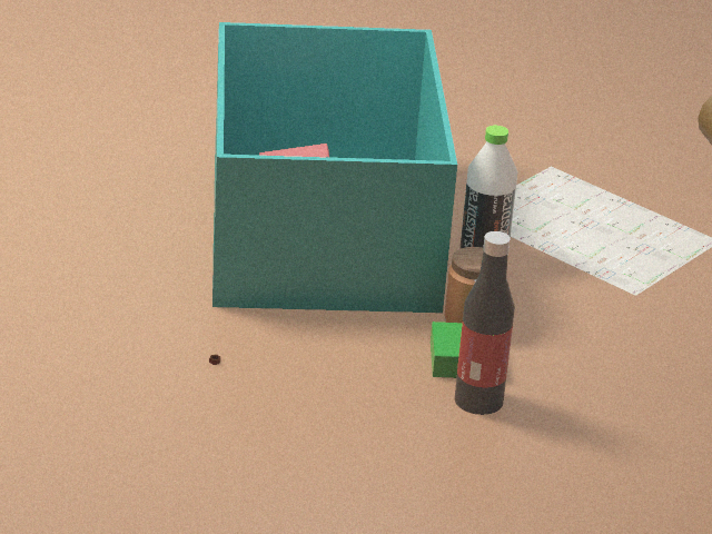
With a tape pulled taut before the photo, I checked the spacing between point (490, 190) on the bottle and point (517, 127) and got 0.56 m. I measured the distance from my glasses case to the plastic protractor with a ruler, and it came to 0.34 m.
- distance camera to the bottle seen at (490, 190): 3.32 m
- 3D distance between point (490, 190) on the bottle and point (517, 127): 0.56 m
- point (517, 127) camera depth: 3.86 m
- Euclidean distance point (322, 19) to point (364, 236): 1.12 m
